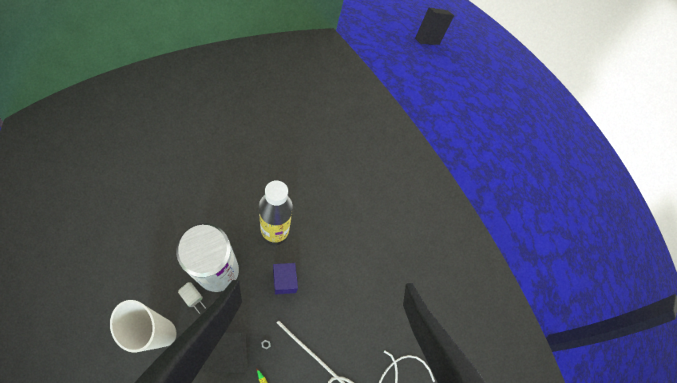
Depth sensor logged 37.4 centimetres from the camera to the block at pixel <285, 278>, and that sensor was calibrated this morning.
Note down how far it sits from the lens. 37.4 centimetres.
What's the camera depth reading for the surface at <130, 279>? 34.7 centimetres.
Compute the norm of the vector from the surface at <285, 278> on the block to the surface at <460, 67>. 234.2 centimetres.
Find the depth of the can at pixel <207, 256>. 30.4 centimetres.
